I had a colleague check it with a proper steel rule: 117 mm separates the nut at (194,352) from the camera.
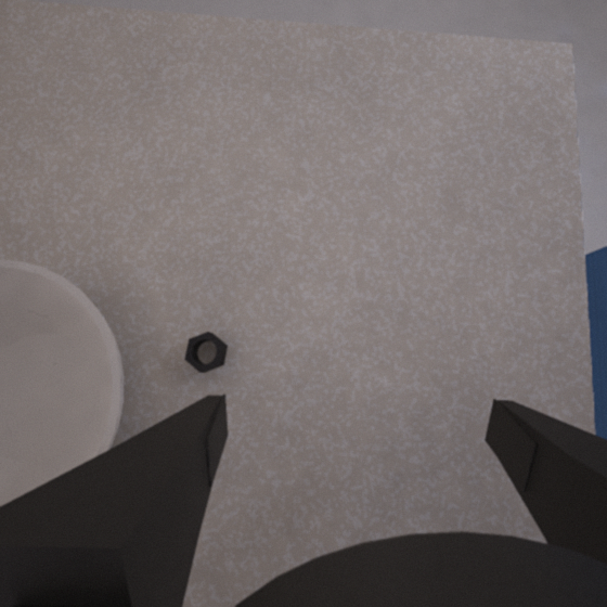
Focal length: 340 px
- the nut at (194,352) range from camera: 117 mm
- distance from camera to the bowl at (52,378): 116 mm
